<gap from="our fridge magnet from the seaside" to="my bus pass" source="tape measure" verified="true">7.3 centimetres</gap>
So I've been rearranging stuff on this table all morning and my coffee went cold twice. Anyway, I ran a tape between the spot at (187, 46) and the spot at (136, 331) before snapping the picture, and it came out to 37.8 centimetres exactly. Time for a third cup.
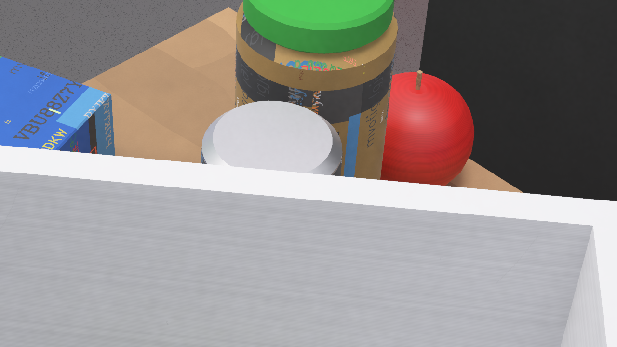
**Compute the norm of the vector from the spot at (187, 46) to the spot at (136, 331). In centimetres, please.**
37.8 centimetres.

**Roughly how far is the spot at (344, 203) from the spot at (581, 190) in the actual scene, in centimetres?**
67.8 centimetres.

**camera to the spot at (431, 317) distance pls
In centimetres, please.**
53.8 centimetres.

